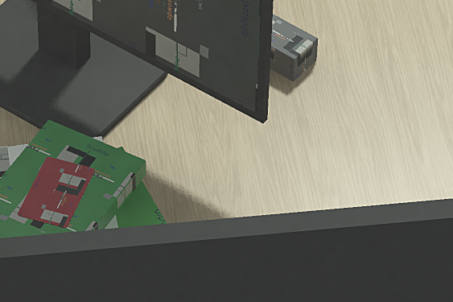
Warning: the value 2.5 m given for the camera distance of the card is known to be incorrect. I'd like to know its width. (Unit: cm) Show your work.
Distance from the camera ≈ 243.1 cm
Edge pixels: (34, 181), (78, 203)
Size in pixels = √((78 - 34)² + (203 - 181)²) = 49 px
Focal length ≈ 2370 px
True size = distance from the camera · size in pixels / focal length = 243.1 · 49 / 2370 = 5.0 cm
